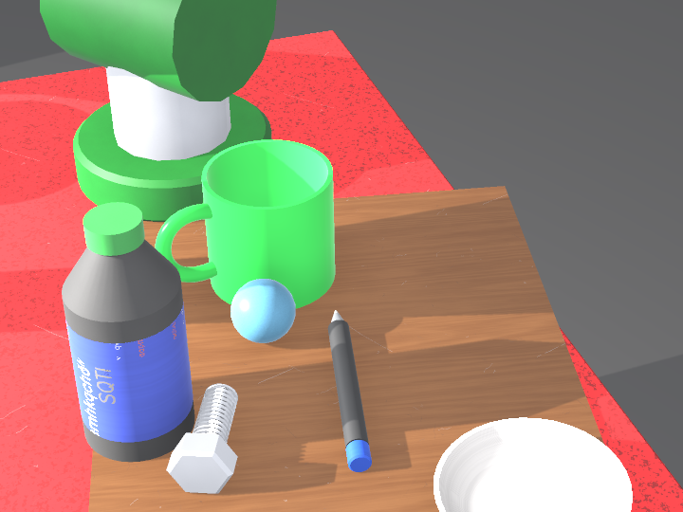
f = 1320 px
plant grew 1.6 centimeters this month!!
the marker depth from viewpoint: 76.2 centimeters
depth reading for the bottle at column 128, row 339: 68.5 centimeters
